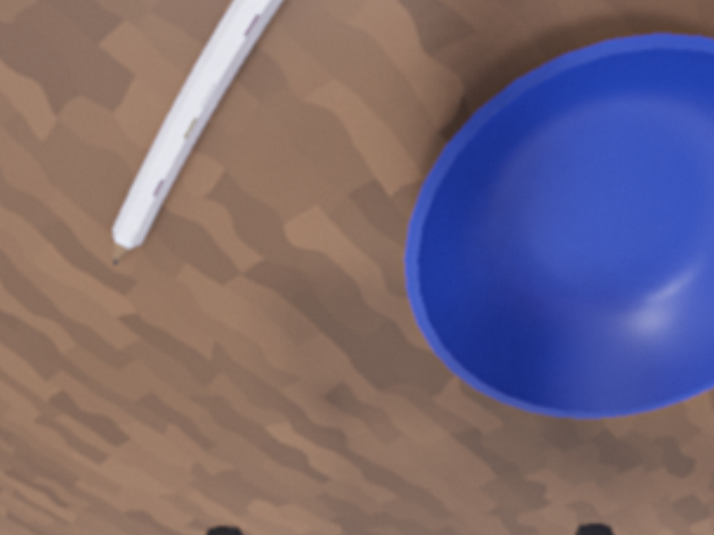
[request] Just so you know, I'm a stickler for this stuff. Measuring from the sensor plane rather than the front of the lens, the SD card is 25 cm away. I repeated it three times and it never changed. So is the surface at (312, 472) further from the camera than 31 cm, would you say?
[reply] No
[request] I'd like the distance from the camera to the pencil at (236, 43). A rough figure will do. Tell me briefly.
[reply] Somewhere near 14 cm.
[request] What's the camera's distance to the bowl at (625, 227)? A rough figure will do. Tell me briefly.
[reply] Somewhere near 17 cm.
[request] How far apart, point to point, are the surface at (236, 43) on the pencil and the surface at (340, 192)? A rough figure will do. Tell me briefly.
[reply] Just about 5 cm.
